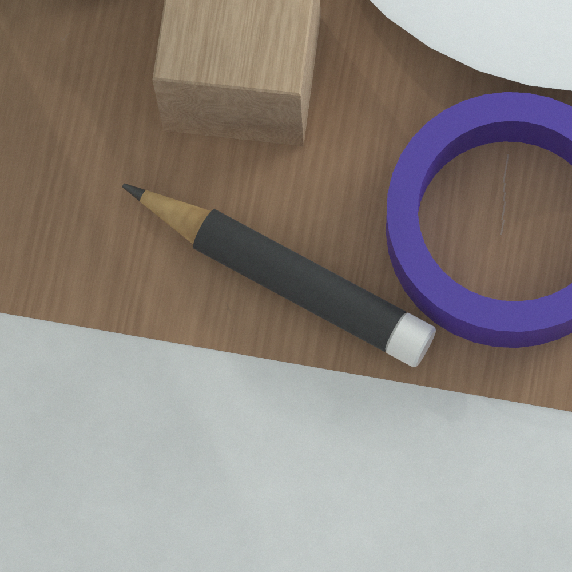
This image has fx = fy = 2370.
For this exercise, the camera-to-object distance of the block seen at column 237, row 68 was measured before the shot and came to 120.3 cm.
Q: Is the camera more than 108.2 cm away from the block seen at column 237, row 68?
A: yes
